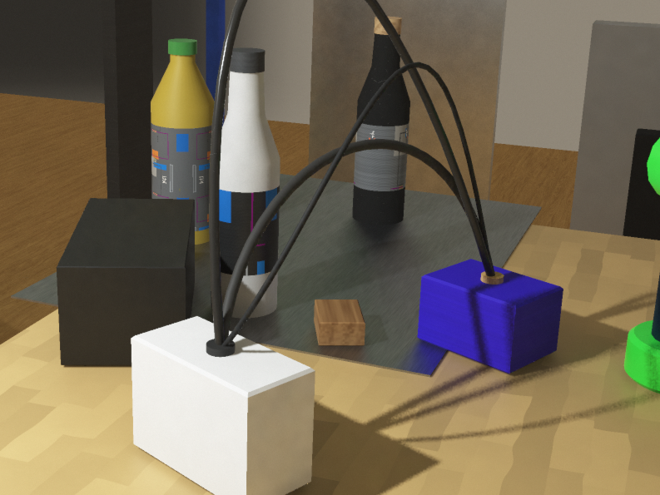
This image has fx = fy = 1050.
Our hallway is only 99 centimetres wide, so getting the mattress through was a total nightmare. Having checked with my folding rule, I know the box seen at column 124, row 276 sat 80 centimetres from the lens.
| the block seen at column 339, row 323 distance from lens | 87 centimetres |
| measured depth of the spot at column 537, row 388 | 82 centimetres |
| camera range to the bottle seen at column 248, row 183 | 89 centimetres |
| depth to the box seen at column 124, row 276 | 80 centimetres |
